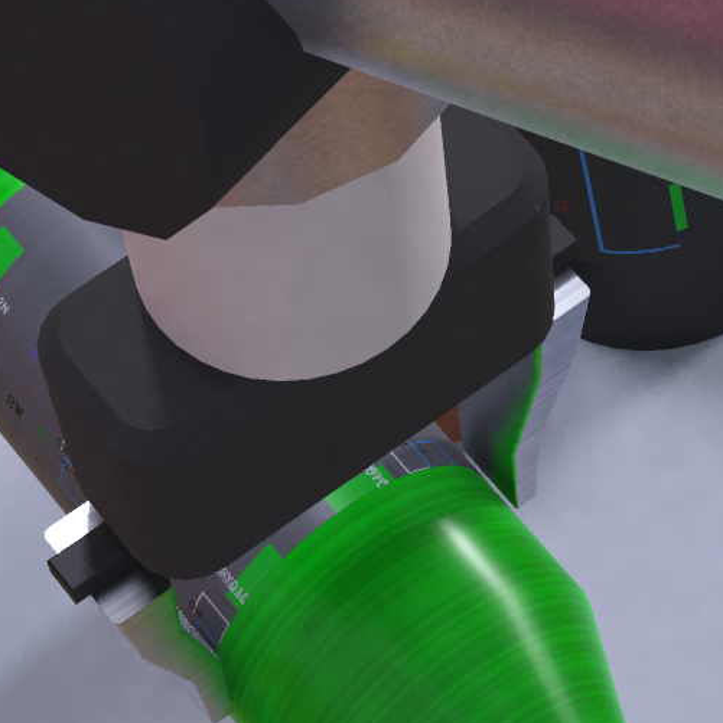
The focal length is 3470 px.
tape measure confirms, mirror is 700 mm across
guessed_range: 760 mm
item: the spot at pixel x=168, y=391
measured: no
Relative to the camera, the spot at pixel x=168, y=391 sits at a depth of 622 mm.
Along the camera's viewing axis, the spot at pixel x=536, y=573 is 730 mm out.
